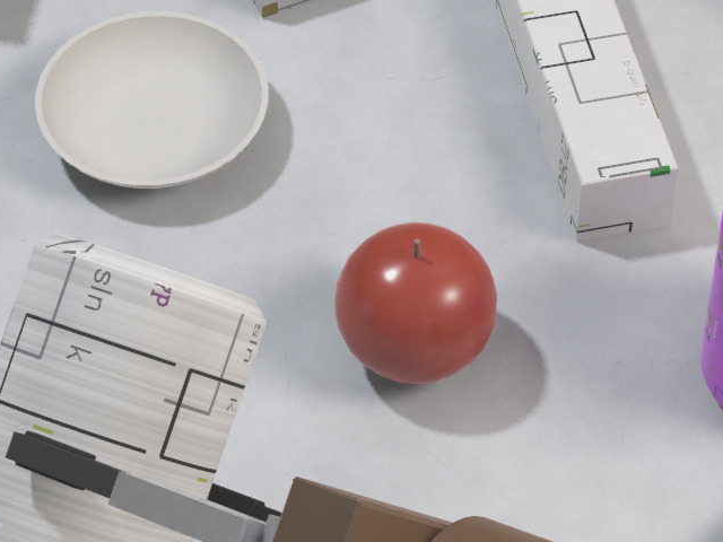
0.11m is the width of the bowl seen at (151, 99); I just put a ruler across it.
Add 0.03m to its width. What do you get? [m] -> 0.14m
